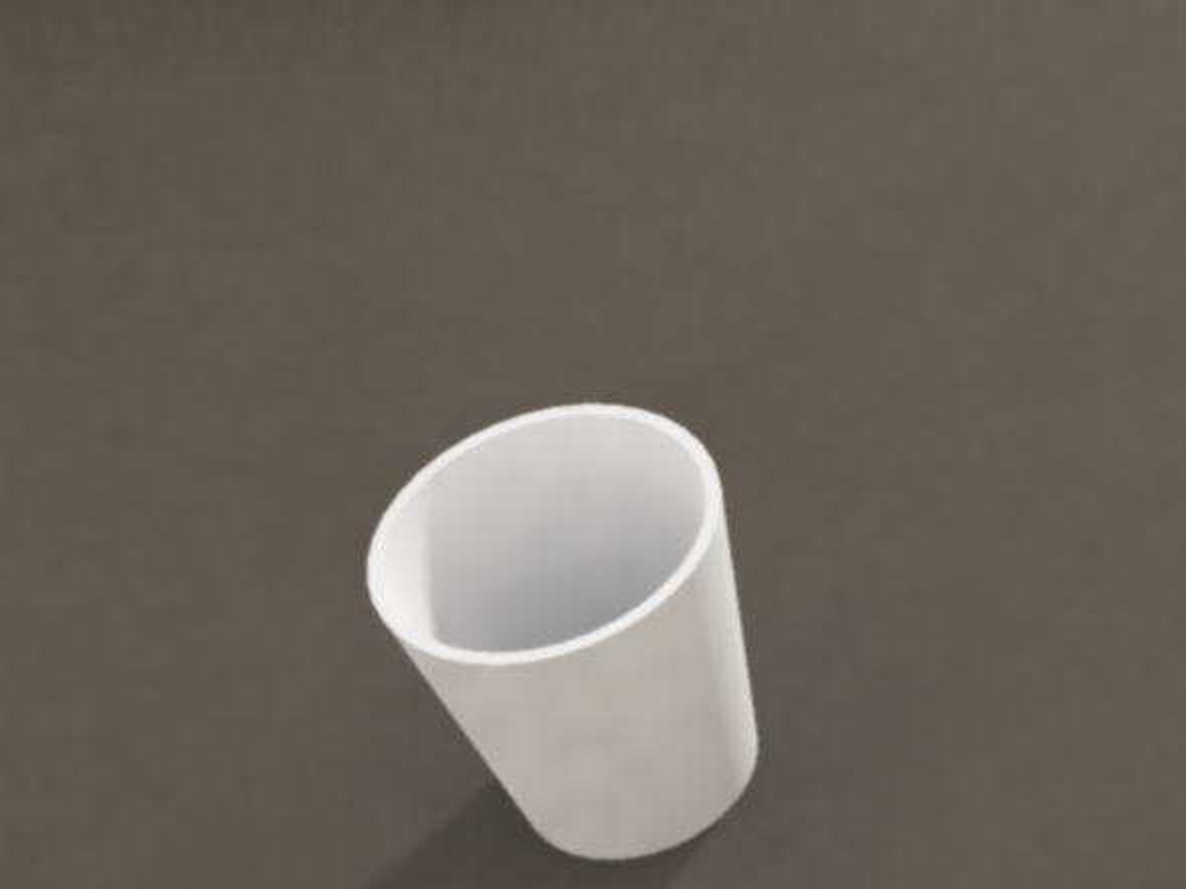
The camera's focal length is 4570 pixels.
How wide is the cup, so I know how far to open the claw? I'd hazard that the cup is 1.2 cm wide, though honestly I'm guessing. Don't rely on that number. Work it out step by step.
Distance from the camera: about 101.3 cm
Opposite edges: (459, 724), (726, 531)
Size in pixels = sqrt((726 - 459)^2 + (724 - 531)^2) = 329 px
True size = distance from the camera * size in pixels / focal length = 101.3 * 329 / 4570 = 7.3 cm
